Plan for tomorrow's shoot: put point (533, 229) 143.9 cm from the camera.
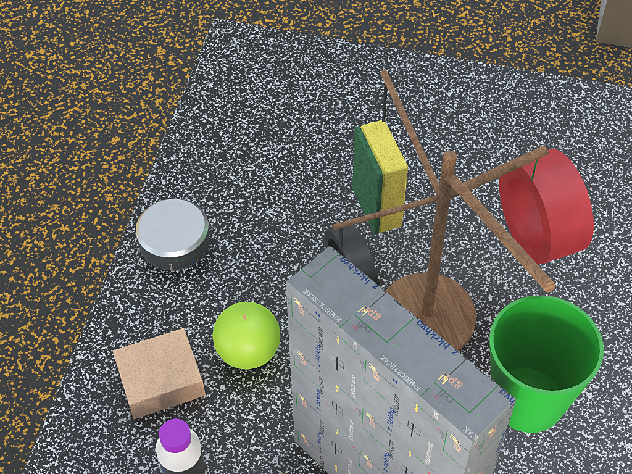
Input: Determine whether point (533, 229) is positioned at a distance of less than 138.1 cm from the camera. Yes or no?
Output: yes
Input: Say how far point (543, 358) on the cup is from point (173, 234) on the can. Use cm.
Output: 49.8 cm
